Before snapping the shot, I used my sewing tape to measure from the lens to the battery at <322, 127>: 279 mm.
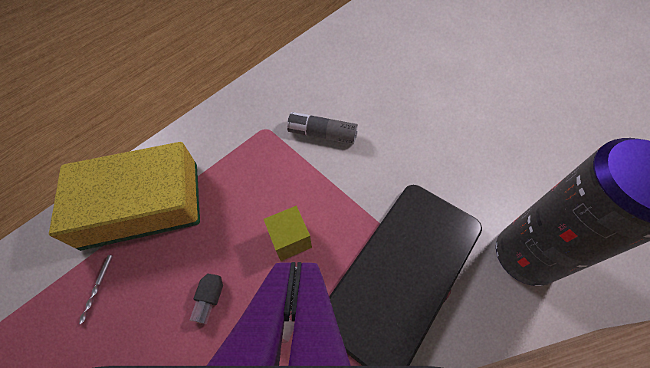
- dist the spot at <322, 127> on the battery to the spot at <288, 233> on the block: 99 mm.
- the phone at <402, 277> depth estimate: 225 mm.
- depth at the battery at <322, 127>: 279 mm.
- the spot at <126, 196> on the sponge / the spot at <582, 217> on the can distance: 266 mm.
